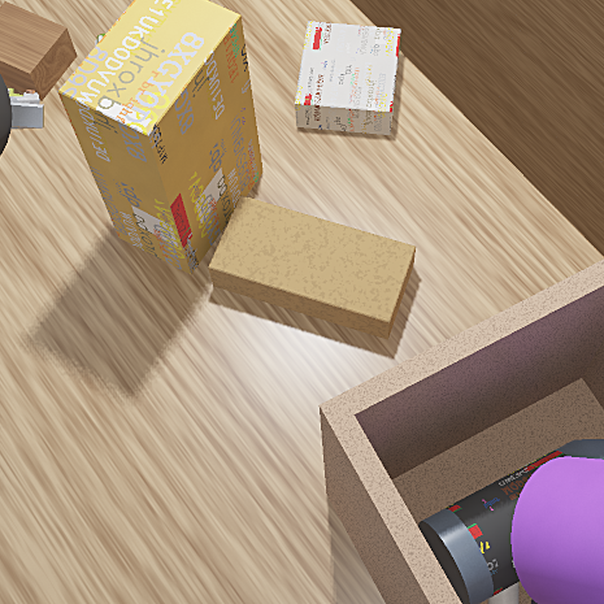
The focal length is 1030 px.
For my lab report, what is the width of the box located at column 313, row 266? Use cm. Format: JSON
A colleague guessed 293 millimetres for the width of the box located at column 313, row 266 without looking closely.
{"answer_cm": 6.6}

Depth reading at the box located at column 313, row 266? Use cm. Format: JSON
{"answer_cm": 69.5}

